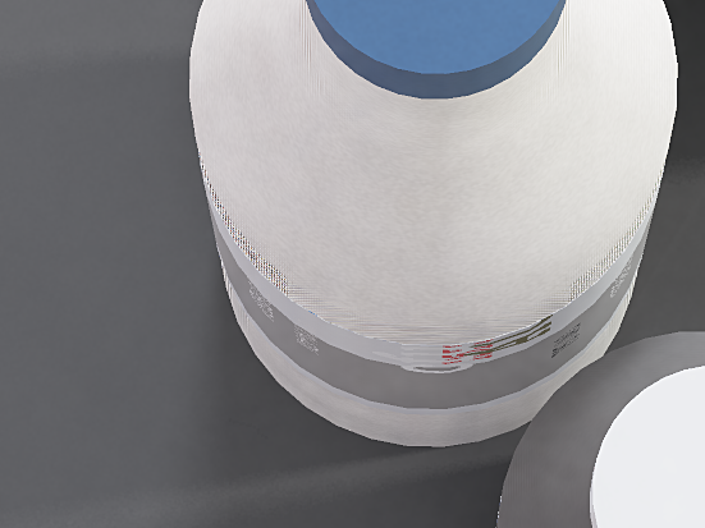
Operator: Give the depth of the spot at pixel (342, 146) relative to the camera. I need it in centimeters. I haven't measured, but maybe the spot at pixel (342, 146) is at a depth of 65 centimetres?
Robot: Seen from the camera, the spot at pixel (342, 146) lies at a depth of 77.4 cm.
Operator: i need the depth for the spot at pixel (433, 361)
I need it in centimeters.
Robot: The depth of the spot at pixel (433, 361) is 84.5 cm.
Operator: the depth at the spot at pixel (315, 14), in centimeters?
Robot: The camera sees the spot at pixel (315, 14) at a depth of 72.7 cm.
